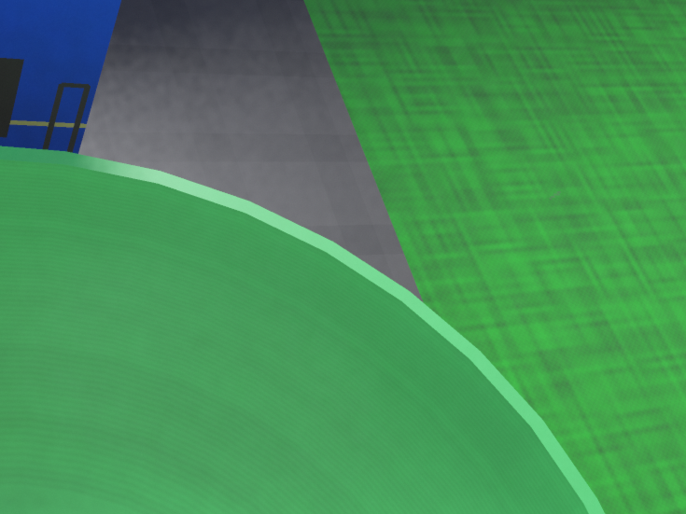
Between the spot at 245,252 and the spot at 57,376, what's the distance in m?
0.038m
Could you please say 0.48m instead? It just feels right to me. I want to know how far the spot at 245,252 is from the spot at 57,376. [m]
0.038m
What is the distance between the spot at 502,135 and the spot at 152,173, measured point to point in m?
0.132m
